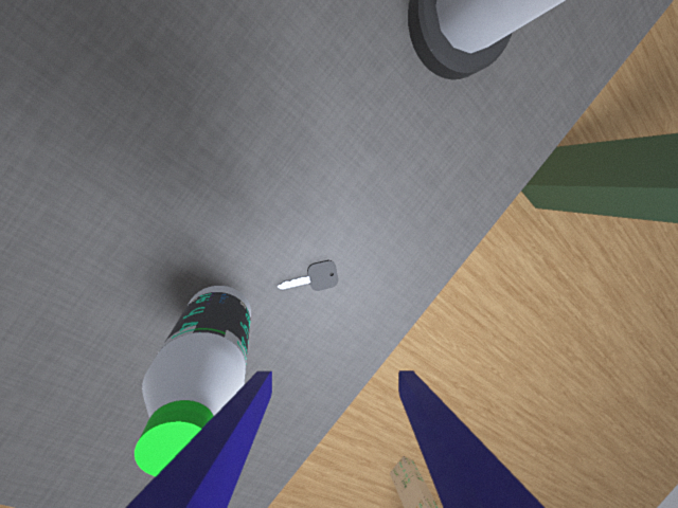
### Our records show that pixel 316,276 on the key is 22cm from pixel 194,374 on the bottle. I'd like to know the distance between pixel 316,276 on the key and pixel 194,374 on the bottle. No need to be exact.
22cm.

